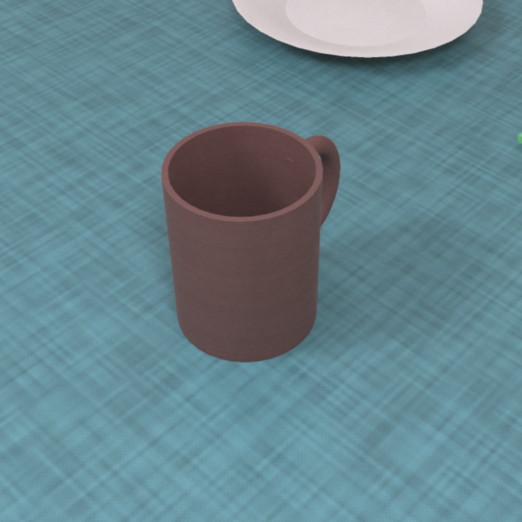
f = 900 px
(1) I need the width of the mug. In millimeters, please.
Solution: 72
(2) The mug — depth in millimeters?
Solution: 401
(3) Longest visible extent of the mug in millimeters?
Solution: 117
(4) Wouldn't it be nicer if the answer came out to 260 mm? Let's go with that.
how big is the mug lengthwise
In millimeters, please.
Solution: 117
